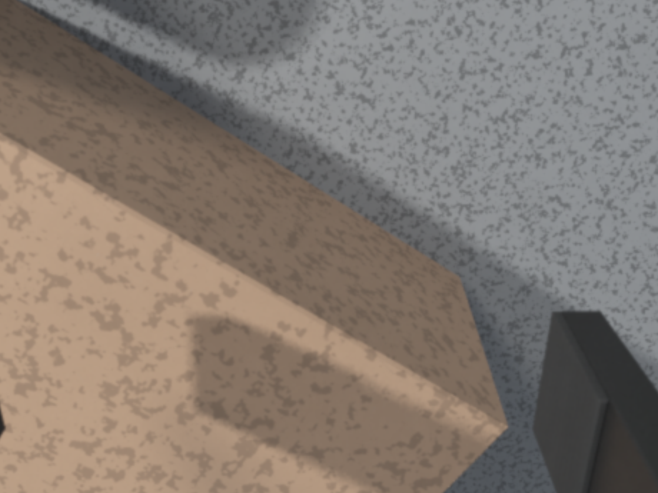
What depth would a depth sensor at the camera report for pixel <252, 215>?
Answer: Its depth is about 16 cm.
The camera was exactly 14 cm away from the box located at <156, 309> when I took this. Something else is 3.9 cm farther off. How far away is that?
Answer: Going by the figure you gave, it's 17.9 cm.
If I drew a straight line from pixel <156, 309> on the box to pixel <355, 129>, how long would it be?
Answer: It comes to 8.2 cm.
